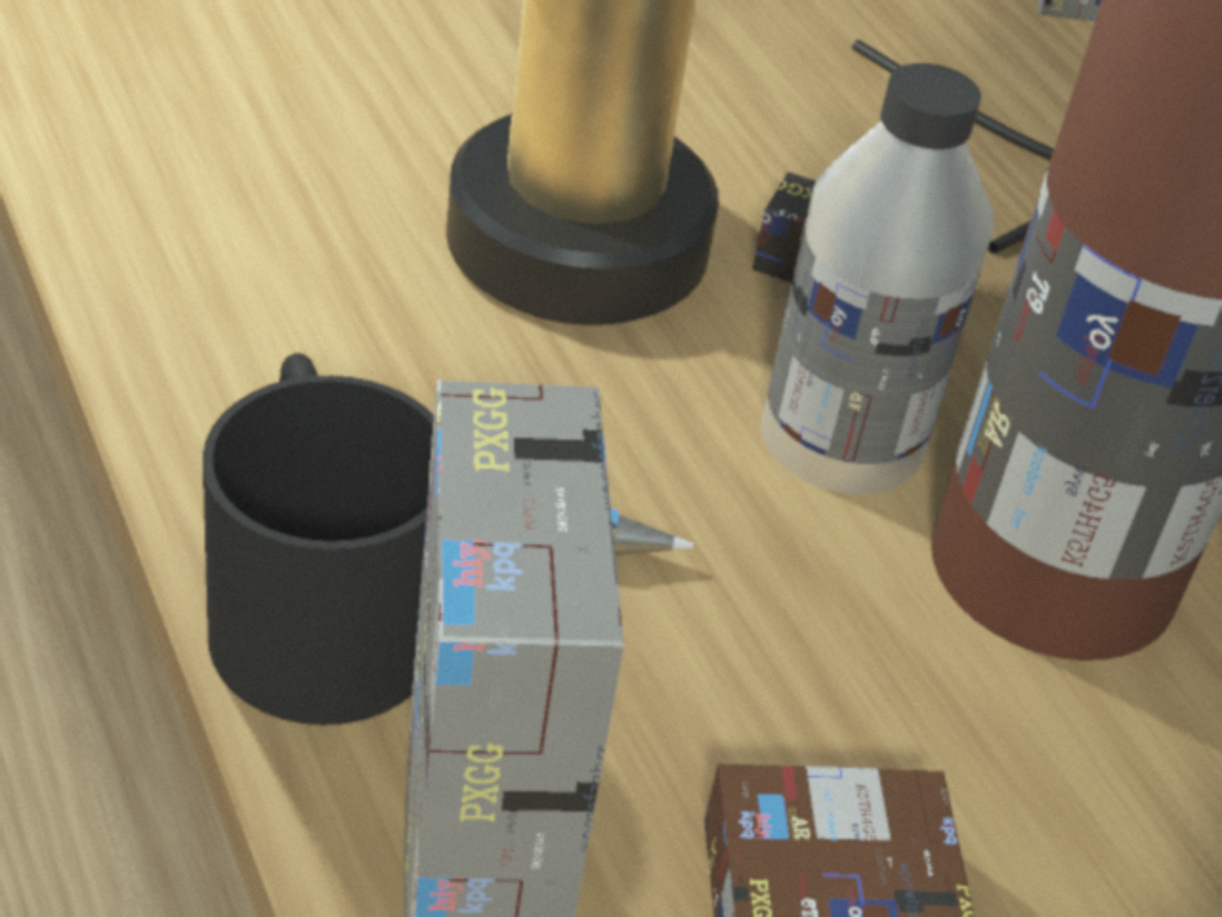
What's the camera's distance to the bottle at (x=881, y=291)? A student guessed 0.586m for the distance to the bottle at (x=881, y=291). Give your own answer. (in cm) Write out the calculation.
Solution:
Actual size ≈ 5.9 cm
Edges: (799, 256), (971, 299)
Size in the image = sqrt((971 - 799)^2 + (299 - 256)^2) = 177 px
Focal length ≈ 2020 px
Distance = focal length * actual size / size in the image = 2020 * 5.9 / 177 = 67.3 cm
